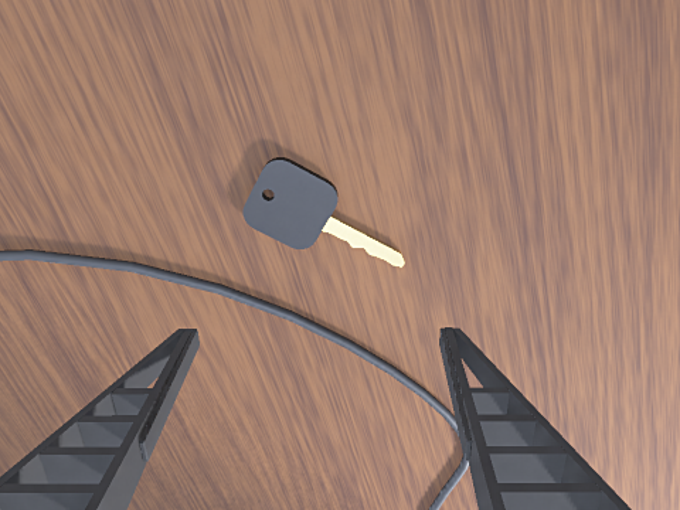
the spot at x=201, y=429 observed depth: 231 millimetres
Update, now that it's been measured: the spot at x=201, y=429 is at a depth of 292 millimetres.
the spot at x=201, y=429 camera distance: 292 millimetres
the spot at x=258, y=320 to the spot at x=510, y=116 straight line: 141 millimetres
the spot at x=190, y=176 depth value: 231 millimetres
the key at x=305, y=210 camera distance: 231 millimetres
